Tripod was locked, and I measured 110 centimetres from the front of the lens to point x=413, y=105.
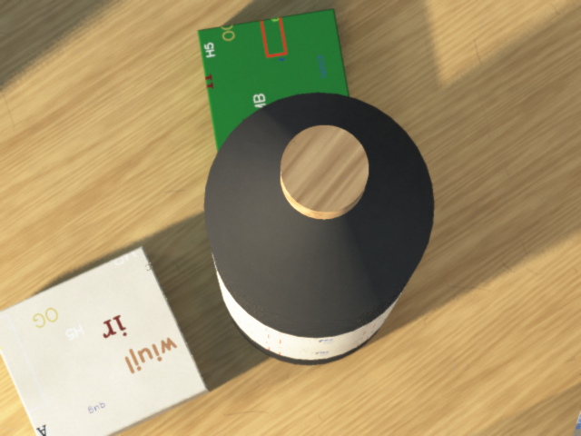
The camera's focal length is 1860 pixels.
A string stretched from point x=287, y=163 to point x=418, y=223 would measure 9.8 centimetres.
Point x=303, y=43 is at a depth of 107.2 centimetres.
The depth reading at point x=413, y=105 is 110 centimetres.
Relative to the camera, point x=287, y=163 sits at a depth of 72.9 centimetres.
